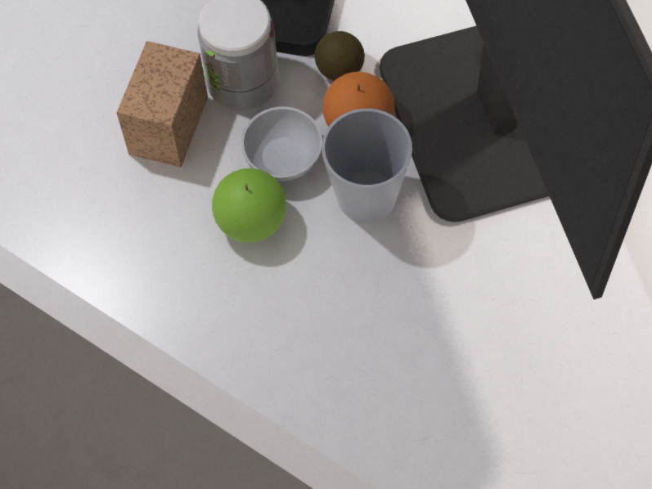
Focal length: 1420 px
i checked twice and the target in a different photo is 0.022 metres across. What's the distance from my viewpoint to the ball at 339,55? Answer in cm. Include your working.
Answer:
True size: about 5.2 cm
Opposite edges: (315, 62), (361, 46)
Size in the image = sqrt((361 - 315)^2 + (62 - 46)^2) = 49 px
Distance = focal length * true size / size in the image = 1420 * 5.2 / 49 = 150.7 cm
